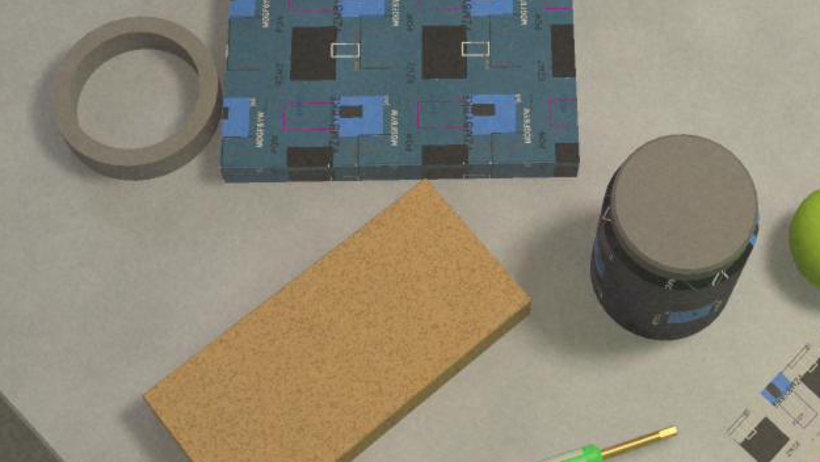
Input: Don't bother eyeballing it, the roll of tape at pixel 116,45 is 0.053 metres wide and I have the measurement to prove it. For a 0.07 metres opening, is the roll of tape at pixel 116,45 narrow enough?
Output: yes
